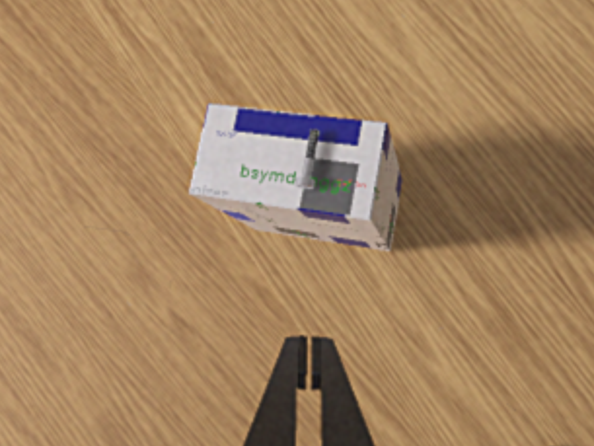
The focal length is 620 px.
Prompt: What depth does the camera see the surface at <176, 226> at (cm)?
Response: 36.8

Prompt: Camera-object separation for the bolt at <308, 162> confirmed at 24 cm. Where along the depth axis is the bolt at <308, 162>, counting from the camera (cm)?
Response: 24

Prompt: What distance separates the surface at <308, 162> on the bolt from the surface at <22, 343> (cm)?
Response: 23.6

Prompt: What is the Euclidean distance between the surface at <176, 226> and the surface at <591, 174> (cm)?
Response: 22.6

